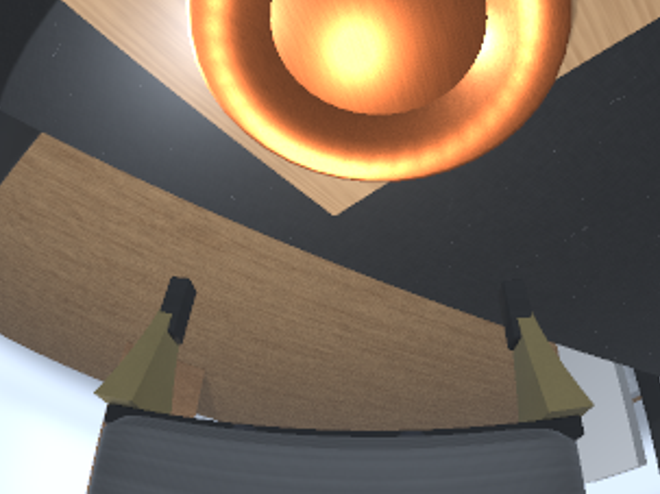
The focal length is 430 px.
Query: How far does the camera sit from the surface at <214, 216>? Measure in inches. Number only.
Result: 69
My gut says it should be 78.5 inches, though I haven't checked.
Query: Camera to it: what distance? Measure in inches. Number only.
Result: 69
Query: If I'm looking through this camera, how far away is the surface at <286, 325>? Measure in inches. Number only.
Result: 94.9
